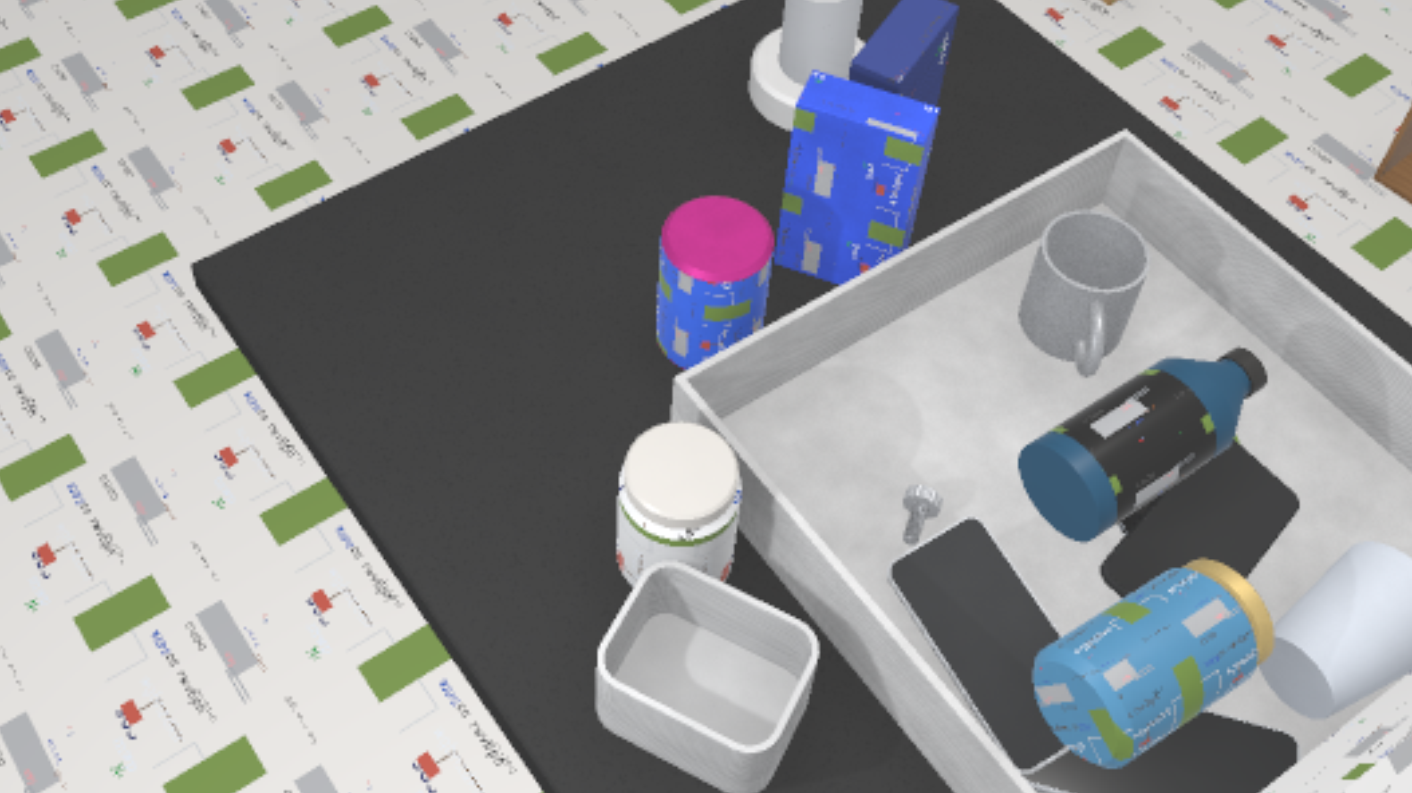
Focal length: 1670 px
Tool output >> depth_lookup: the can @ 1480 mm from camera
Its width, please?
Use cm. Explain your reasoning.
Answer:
Depth ≈ 148.0 cm (from the question)
Opposite edges: (661, 280), (768, 286)
Apparent span = √((768 - 661)² + (286 - 280)²) = 107 px
True span = depth · apparent span / focal length = 148.0 · 107 / 1670 = 9.5 cm
